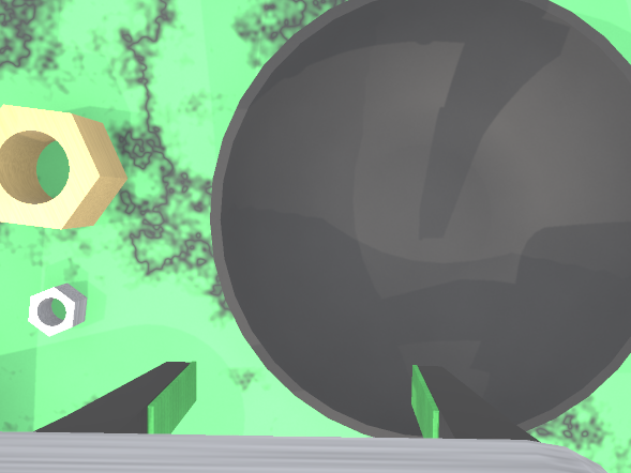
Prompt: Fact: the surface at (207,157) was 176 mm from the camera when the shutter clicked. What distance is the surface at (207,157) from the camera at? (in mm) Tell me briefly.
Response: The distance between the lens and the surface at (207,157) is 176 mm.

